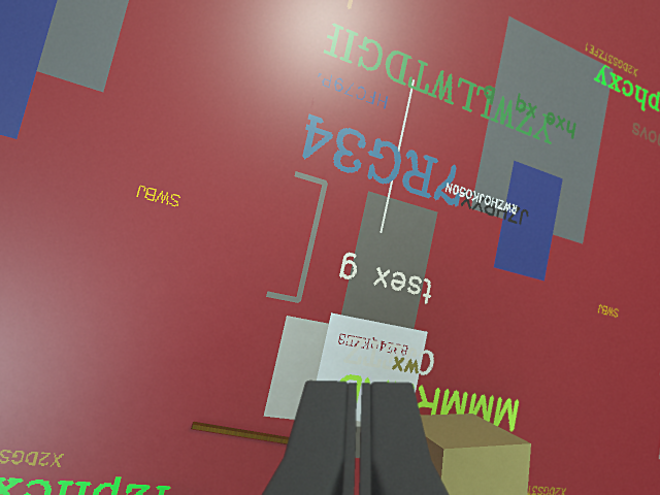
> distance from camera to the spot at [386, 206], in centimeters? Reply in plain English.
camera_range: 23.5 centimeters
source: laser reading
23.5 centimeters.
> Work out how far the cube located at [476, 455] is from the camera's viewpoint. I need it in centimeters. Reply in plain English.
20 centimeters from the camera.
